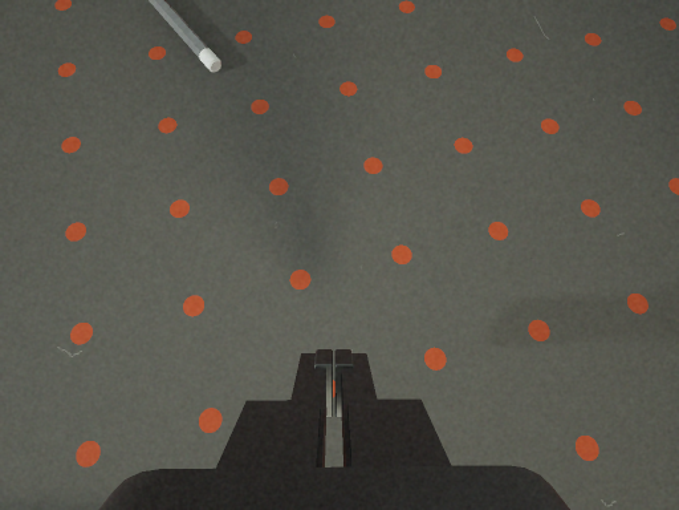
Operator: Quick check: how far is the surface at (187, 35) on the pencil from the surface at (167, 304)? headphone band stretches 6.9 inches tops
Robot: 6.8 inches
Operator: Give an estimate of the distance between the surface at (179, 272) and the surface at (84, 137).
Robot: 4.2 inches
